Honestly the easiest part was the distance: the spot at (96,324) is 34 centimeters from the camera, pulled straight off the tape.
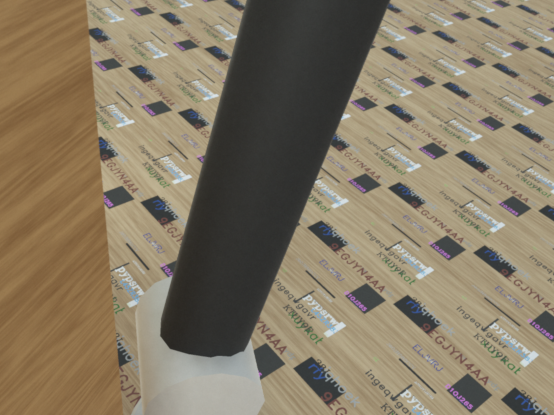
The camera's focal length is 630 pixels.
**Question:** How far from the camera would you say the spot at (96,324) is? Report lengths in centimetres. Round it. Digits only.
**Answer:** 34

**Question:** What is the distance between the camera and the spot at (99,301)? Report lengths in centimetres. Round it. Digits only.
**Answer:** 33

